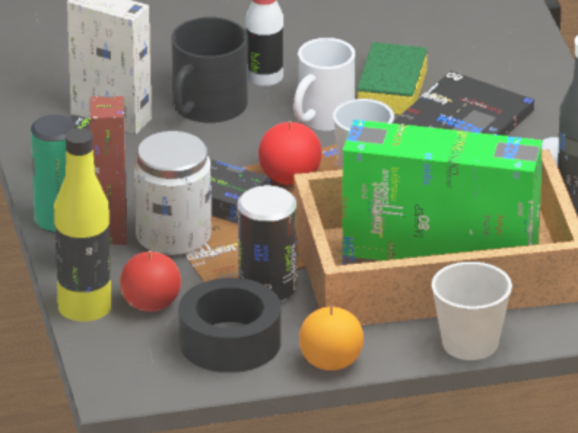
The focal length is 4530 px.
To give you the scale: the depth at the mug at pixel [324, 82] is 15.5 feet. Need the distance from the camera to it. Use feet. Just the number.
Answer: 15.5
